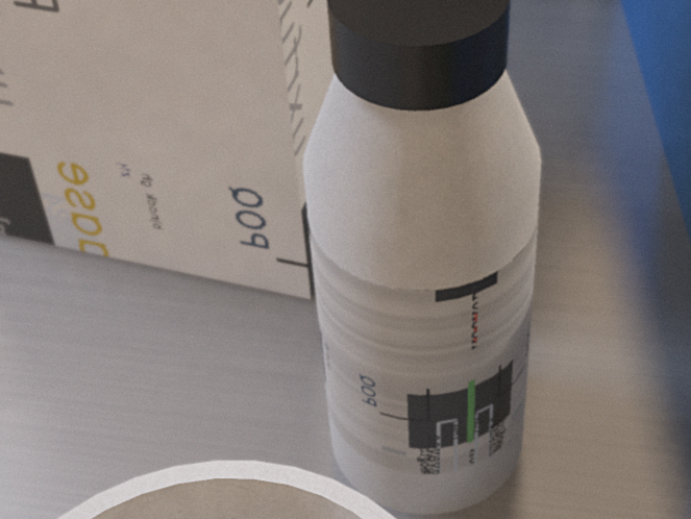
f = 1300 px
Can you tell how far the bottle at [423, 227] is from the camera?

0.219m.

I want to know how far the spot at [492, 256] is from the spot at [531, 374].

0.084m.

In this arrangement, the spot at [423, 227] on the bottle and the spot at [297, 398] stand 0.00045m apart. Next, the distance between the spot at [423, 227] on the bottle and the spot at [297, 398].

I think there's been a mix-up: it looks like 0.096m, not 0.00045m.

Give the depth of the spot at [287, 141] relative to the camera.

0.287m.

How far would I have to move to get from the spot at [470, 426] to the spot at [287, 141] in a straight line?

0.076m.

